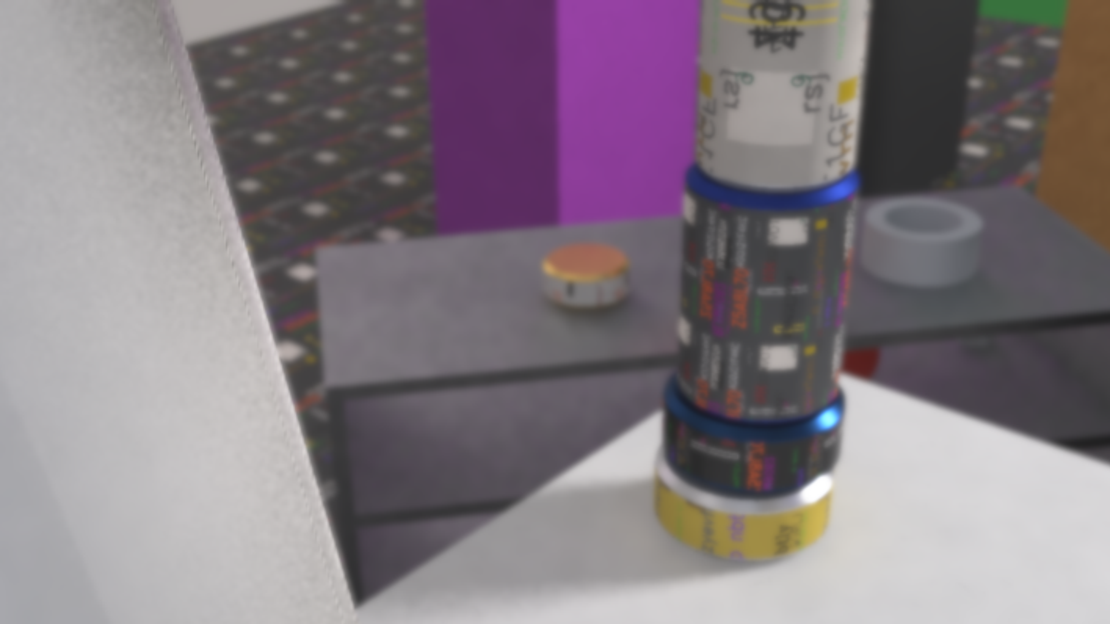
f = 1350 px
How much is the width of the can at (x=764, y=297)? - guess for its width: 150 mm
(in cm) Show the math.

Distance from the camera ≈ 59.4 cm
Opposite edges: (681, 290), (847, 298)
Size in the image = √((847 − 681)² + (298 − 290)²) = 166 px
True size = distance from the camera × size in the image ÷ focal length = 59.4 × 166 ÷ 1350 = 7.3 cm
